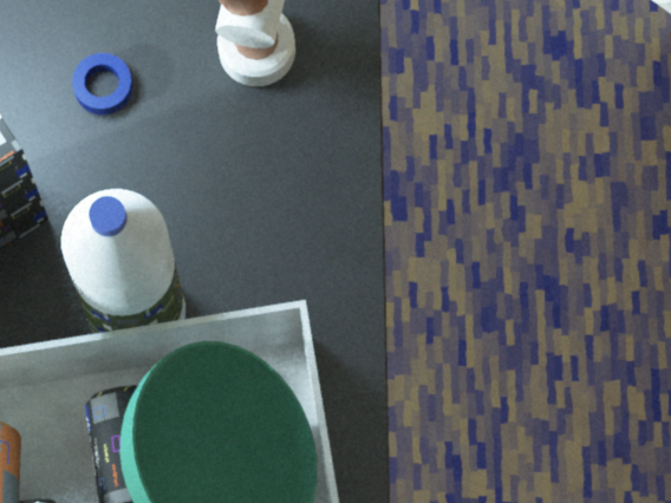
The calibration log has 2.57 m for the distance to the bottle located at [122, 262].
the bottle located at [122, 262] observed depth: 2.57 m
